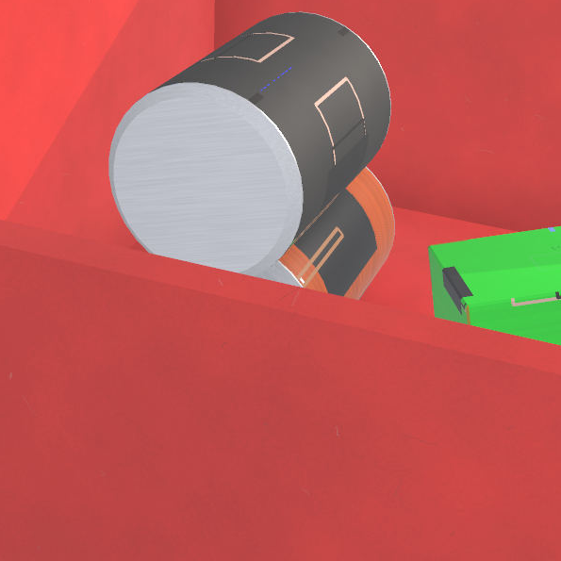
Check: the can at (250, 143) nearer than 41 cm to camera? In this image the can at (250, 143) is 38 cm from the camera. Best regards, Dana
Yes
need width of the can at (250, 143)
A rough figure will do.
6 cm wide.
